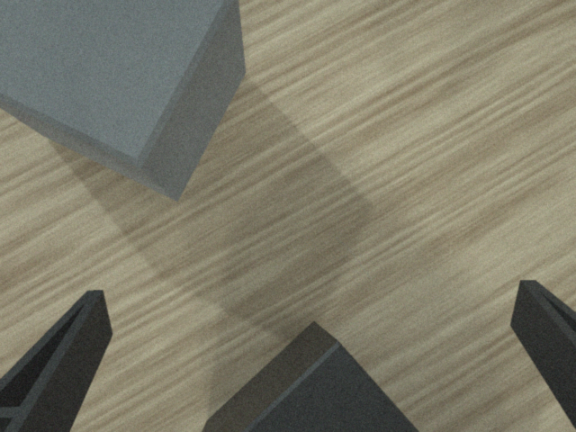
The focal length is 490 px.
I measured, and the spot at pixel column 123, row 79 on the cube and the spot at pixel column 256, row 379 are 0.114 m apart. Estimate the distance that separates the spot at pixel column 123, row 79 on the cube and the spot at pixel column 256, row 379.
0.114 m
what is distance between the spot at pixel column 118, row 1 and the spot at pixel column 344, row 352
0.121 m
